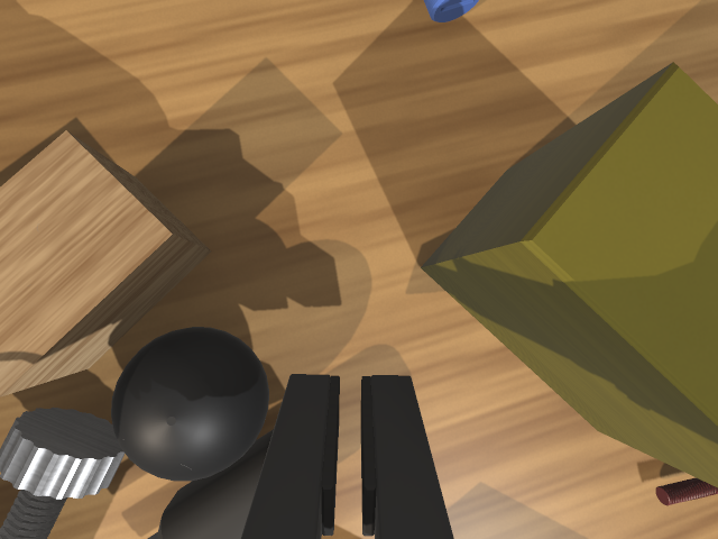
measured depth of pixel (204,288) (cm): 14
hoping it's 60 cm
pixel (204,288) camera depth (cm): 14
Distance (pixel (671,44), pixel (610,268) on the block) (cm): 14
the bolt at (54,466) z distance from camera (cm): 11
